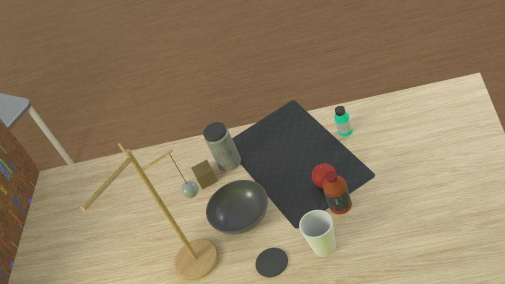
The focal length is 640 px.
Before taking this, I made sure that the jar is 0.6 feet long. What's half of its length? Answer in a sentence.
Going by the figure you gave, it's 0.3 feet.
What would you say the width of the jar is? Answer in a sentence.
The width across the jar works out to 0.3 feet.
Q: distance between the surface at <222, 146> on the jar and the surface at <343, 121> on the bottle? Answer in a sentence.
The segment joining the surface at <222, 146> on the jar and the surface at <343, 121> on the bottle has a length of 1.4 feet.
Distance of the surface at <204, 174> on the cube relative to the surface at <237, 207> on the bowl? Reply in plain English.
Straight-line distance, the surface at <237, 207> on the bowl to the surface at <204, 174> on the cube: 0.5 feet.
